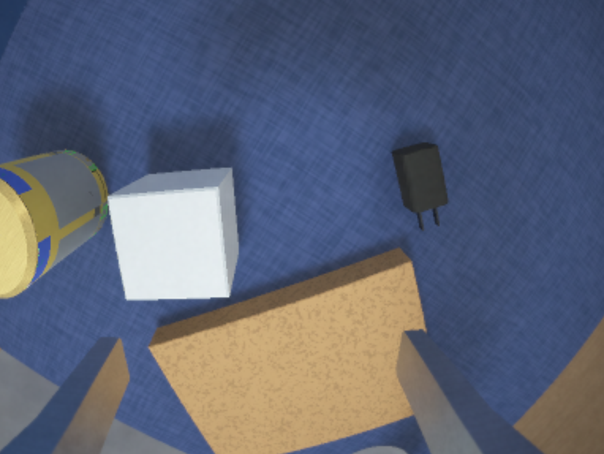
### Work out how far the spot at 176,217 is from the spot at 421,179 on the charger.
6.3 inches.

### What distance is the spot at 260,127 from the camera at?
10.3 inches.

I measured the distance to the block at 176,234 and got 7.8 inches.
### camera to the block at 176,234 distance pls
7.8 inches.

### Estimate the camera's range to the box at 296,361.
11.1 inches.

